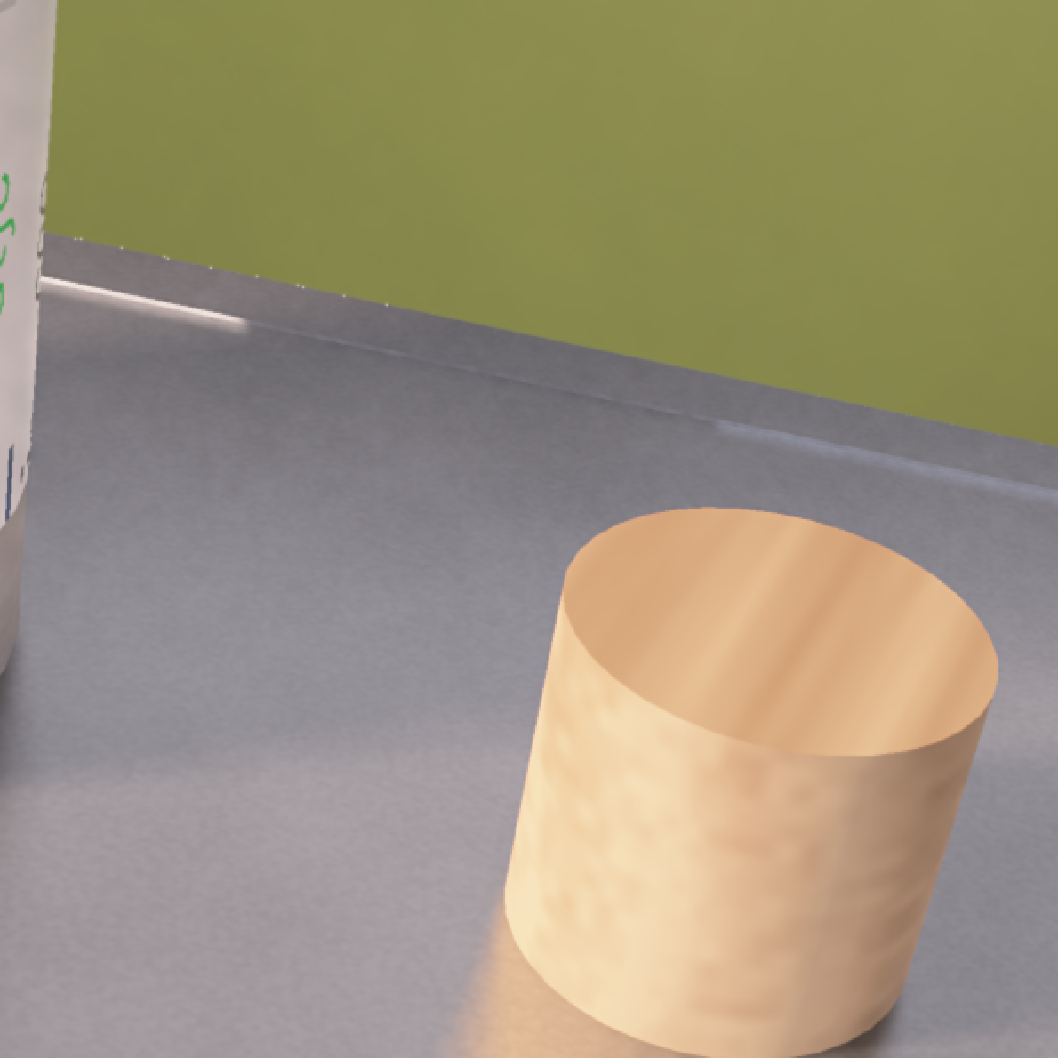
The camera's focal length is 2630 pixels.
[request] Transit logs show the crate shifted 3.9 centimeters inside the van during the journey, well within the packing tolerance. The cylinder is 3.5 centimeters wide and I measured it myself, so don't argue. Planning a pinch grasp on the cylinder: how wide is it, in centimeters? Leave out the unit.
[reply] 3.5
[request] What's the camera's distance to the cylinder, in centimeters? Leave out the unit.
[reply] 20.3
